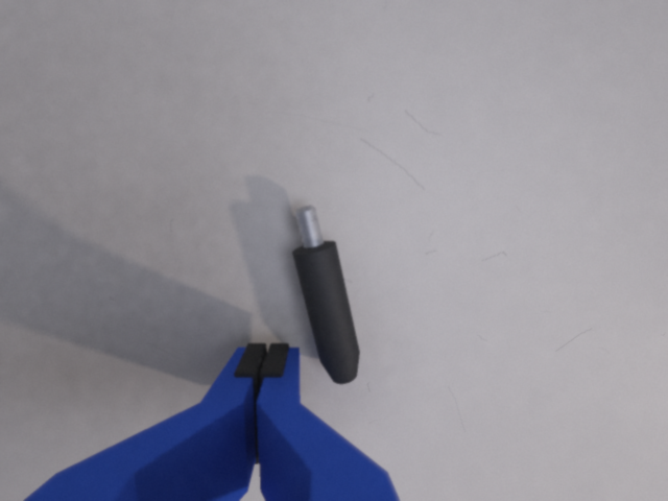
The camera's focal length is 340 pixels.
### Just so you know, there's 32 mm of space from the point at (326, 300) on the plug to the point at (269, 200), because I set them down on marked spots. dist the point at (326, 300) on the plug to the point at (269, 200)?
32 mm

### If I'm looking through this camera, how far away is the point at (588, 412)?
Around 118 mm

